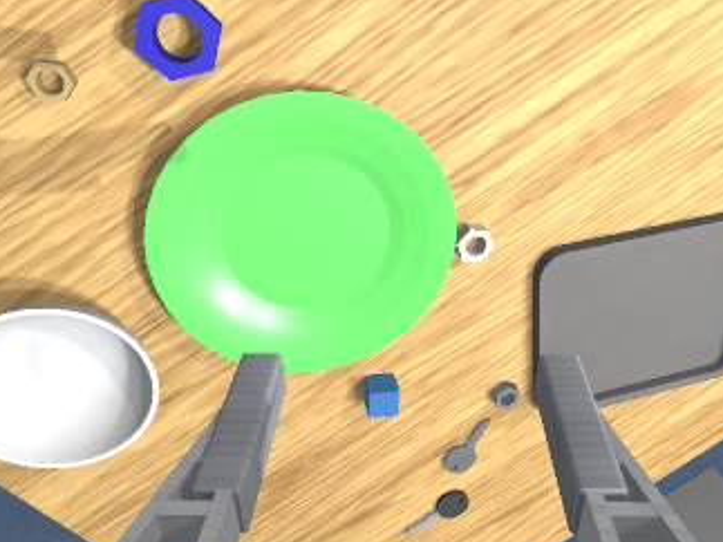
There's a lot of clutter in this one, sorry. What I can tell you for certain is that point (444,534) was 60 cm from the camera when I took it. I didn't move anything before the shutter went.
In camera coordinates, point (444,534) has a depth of 60 cm.
